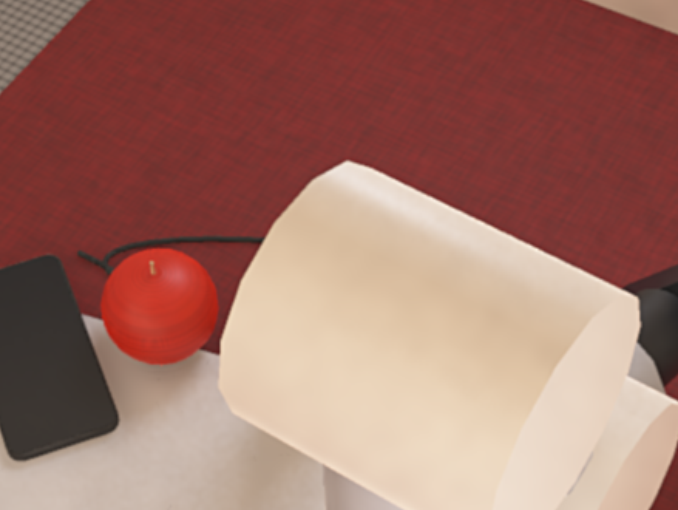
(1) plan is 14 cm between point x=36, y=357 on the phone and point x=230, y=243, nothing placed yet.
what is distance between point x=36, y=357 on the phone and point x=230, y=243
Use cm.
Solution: 15.5
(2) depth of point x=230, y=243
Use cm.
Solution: 128.3
